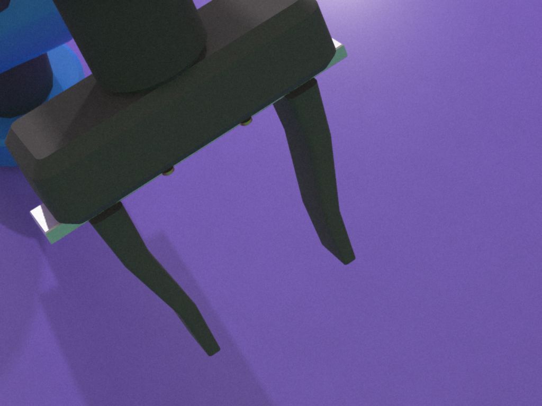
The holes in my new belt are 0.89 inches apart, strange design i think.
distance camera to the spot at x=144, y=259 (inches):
19
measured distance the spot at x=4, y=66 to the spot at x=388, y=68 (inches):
12.2
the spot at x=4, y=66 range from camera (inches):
36.9
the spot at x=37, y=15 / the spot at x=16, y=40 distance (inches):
1
